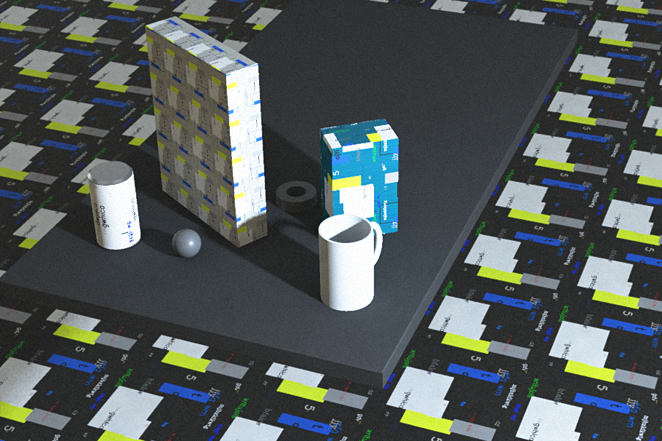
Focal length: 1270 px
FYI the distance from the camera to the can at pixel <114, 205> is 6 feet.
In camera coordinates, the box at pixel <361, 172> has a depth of 6 feet.
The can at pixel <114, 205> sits 6 feet from the camera.
